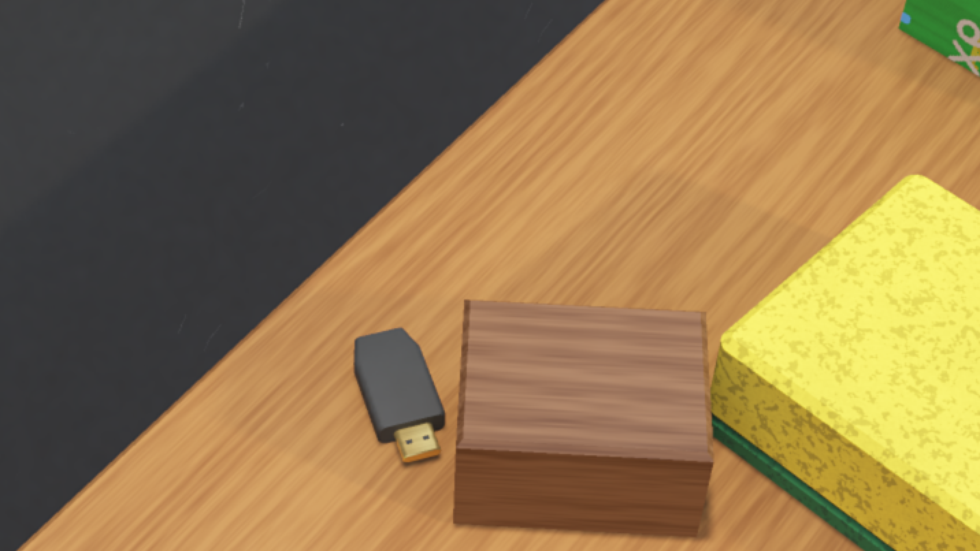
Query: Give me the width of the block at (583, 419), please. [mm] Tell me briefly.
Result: It measures about 48 mm.
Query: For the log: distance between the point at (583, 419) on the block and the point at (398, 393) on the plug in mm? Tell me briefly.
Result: That's roughly 48 mm.
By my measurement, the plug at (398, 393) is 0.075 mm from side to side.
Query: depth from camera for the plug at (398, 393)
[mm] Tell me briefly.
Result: The plug at (398, 393) sits about 379 mm away.
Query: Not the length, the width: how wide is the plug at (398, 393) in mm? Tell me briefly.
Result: I think there's been a mix-up: it looks like 15 mm, not 0.075 mm.
